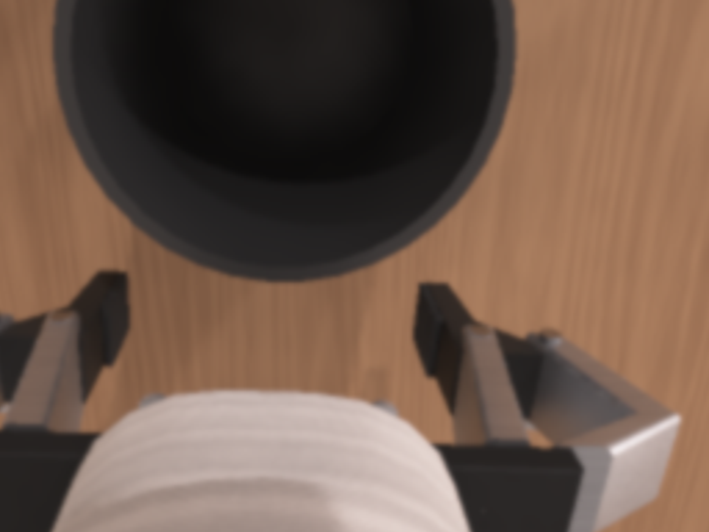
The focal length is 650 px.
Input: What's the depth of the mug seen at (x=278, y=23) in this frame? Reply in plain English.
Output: It's about 7 in away.
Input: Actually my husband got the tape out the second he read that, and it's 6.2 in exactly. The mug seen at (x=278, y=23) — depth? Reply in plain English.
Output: 6.2 in from the camera.
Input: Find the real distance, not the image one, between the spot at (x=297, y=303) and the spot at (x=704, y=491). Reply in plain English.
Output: I get 5.8 in.
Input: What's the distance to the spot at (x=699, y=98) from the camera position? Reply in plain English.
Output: Depth: 7.1 in.
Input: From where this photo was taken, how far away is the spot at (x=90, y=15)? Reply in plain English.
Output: The camera is 3.8 in from the spot at (x=90, y=15).
